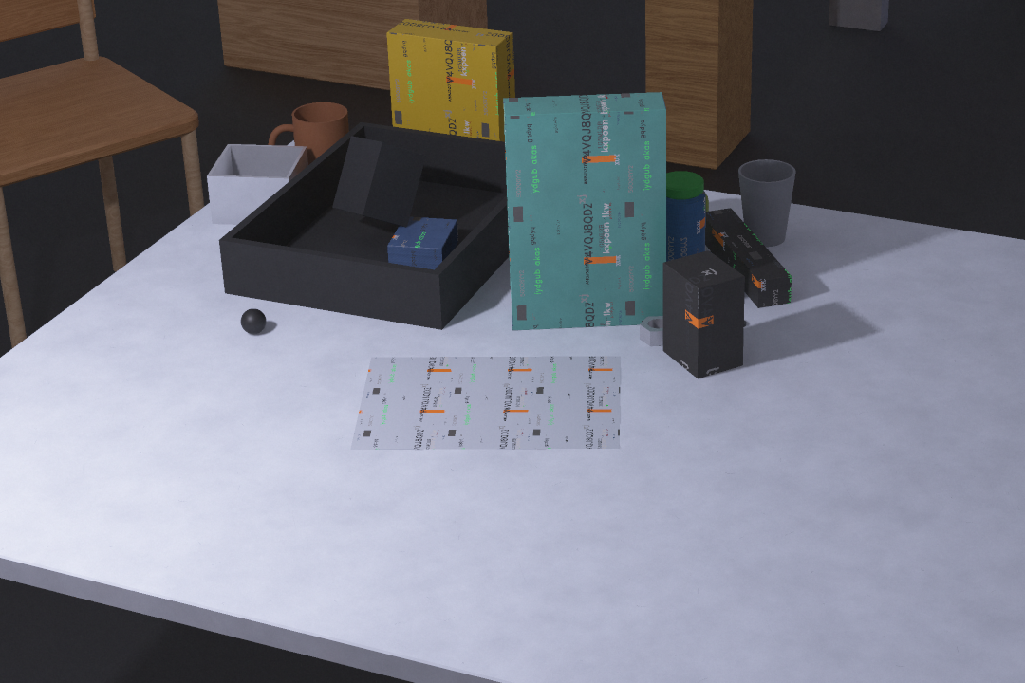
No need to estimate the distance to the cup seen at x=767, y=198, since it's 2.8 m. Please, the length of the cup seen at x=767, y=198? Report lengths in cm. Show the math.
Distance ≈ 280.0 cm (from the question)
Edges: (756, 237), (768, 160)
Size in the image = √((768 − 756)² + (237 − 160)²) = 78 px
Focal length ≈ 2110 px
Physical size = distance × size in the image ÷ focal length = 280.0 × 78 ÷ 2110 = 10.4 cm
